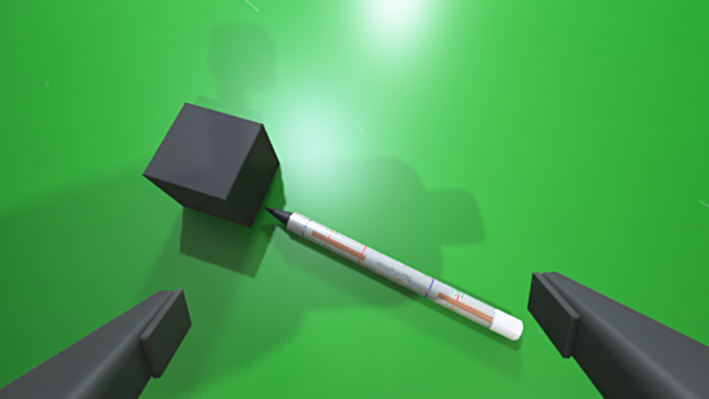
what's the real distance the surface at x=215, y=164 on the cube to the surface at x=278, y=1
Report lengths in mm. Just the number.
143
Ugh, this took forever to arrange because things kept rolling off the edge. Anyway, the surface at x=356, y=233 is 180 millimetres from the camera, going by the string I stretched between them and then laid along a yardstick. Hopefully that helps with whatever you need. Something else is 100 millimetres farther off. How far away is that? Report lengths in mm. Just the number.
280
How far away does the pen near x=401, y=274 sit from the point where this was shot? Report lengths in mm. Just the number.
163
